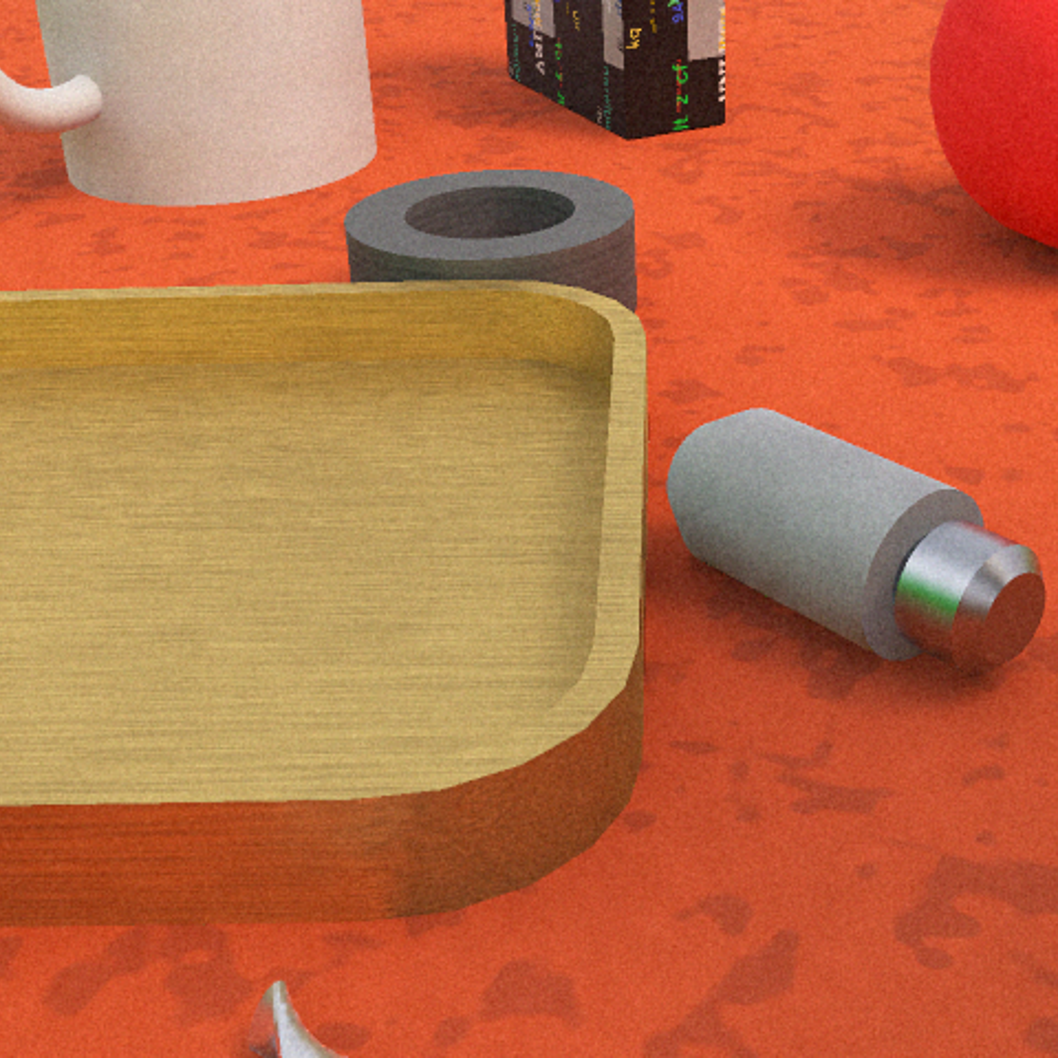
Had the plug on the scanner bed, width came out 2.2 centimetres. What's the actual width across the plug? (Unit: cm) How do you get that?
Actual size ≈ 2.2 cm (as stated)
So the width is 2.2 cm.
